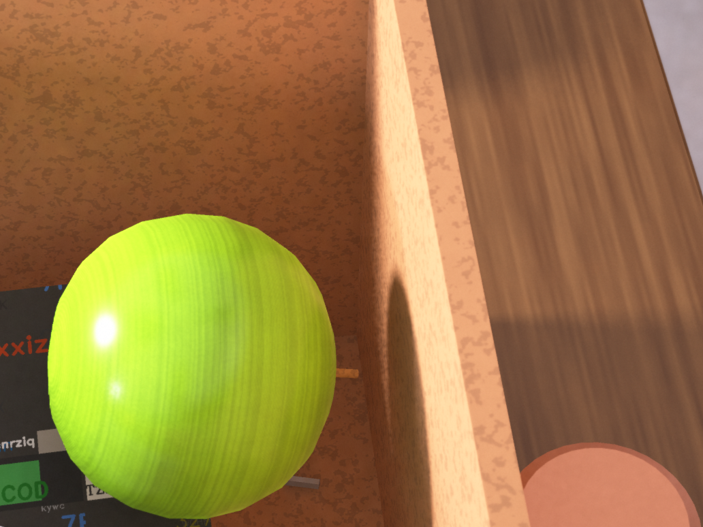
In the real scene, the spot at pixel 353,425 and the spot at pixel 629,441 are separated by 0.098 m, point to point.
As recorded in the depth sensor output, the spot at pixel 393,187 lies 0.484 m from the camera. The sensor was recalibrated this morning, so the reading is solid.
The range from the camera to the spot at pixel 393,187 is 0.484 m.
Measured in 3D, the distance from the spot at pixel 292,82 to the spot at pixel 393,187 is 0.063 m.
